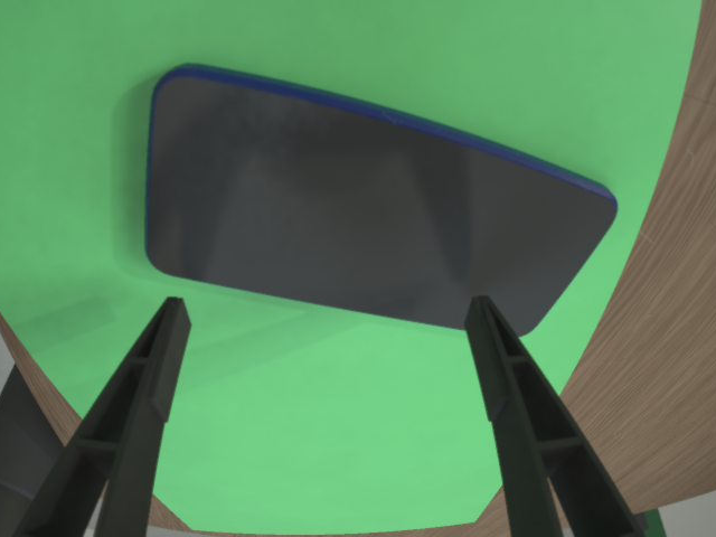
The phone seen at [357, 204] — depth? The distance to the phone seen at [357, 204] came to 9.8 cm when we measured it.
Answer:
According to the information above, 9.8 cm.
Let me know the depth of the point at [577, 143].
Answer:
The camera is 9.7 cm from the point at [577, 143].
